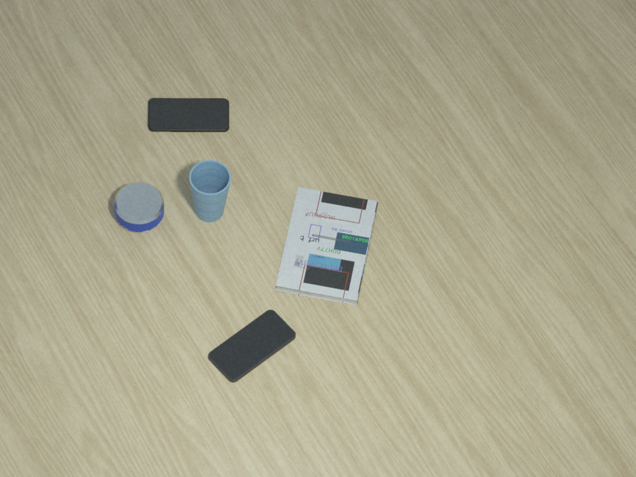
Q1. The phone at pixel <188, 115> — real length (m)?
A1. Approximately 0.14m.

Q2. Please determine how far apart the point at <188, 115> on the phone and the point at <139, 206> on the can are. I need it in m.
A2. Approximately 0.22m.

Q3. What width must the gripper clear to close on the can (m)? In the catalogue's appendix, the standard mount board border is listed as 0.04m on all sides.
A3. Approximately 0.08m.

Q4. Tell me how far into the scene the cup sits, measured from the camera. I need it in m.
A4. Approximately 4.78m.

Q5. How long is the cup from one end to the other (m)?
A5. Approximately 0.11m.

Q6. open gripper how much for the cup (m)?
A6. Approximately 0.06m.

